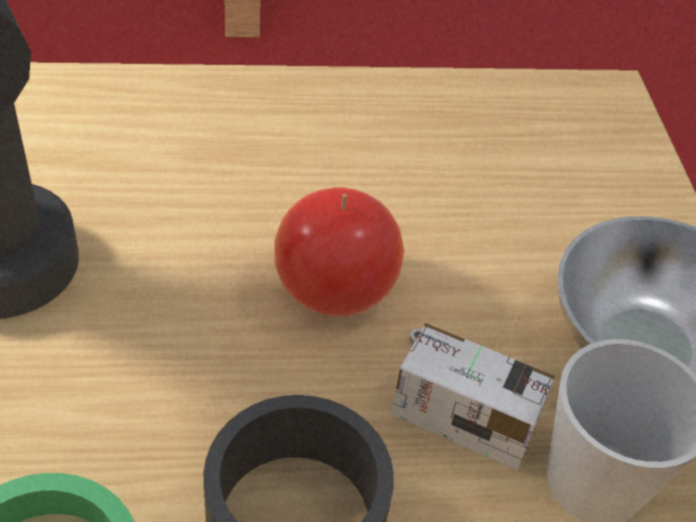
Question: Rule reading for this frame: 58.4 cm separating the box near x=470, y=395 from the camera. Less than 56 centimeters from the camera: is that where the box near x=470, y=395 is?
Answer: no

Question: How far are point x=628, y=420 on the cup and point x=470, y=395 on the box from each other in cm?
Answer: I get 10.5 centimeters.

